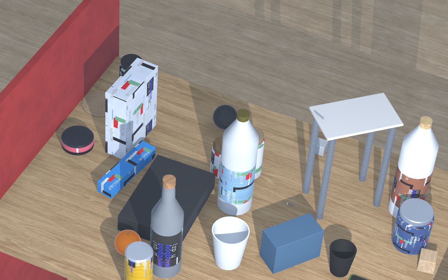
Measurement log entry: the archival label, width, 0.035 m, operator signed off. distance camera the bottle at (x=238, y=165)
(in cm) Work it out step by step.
Actual size ≈ 8.5 cm
Endpoints: (221, 160), (255, 163)
Size in the image = √((255 - 221)² + (163 - 160)²) = 34 px
Focal length ≈ 1290 px
Depth = focal length × actual size / size in the image = 1290 × 8.5 / 34 = 322.5 cm
